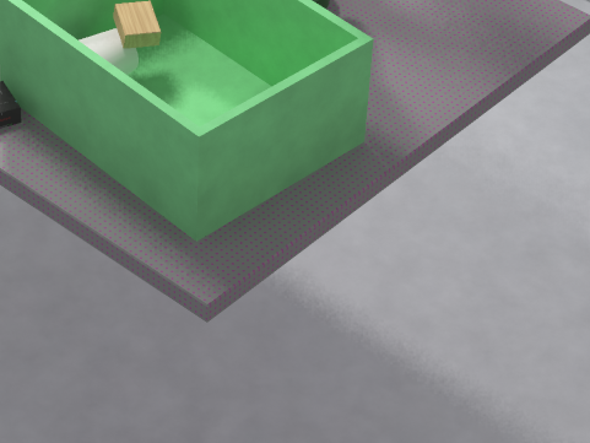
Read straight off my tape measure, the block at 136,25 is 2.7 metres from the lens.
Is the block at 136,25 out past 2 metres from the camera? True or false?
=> true
